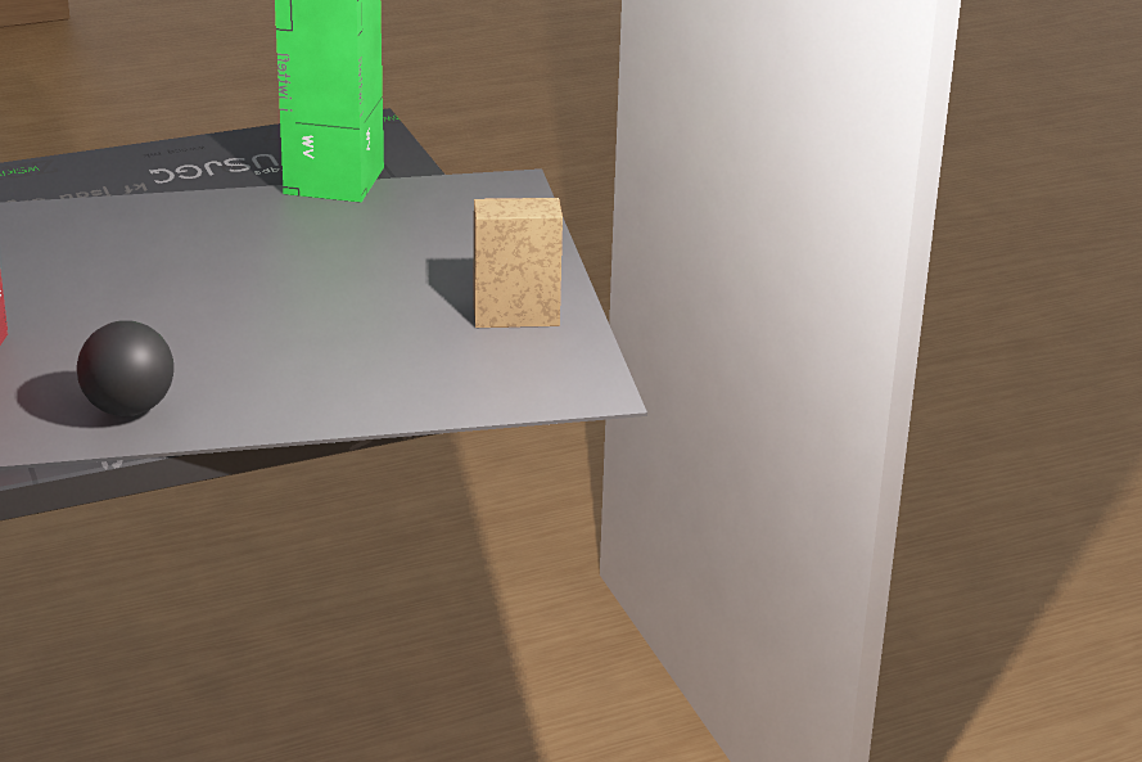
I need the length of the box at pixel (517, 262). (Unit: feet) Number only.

0.3

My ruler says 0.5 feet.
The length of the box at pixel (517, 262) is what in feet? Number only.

0.5

